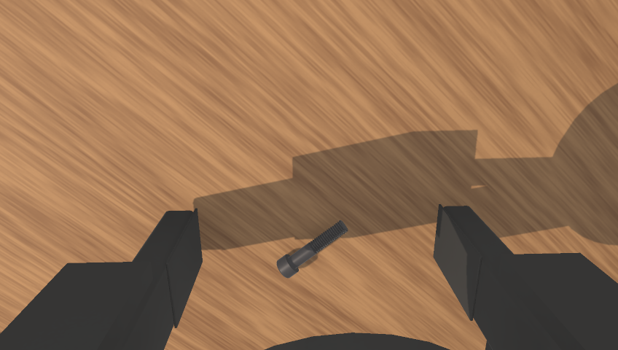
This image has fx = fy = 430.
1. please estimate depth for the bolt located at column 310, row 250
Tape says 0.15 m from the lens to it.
0.15 m
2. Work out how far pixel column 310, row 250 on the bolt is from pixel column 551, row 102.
0.095 m
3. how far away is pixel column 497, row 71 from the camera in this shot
0.138 m
